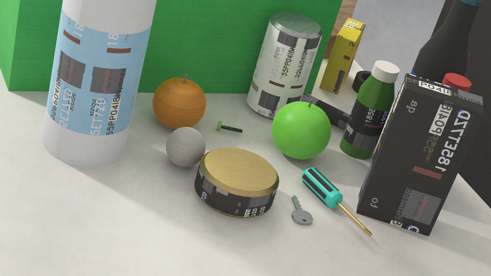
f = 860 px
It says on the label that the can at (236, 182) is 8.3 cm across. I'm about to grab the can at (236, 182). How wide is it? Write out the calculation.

Real size = 8.3 cm (given)
So the width is 8.3 cm.
